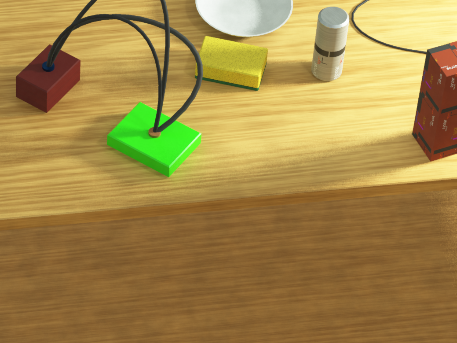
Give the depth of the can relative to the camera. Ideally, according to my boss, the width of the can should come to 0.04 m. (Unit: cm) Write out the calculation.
Real span ≈ 5.3 cm
Edges: (314, 41), (345, 45)
Span in the image = √((345 - 314)² + (45 - 41)²) = 31 px
Focal length ≈ 2420 px
Depth = focal length × real span / span in the image = 2420 × 5.3 / 31 = 413.7 cm
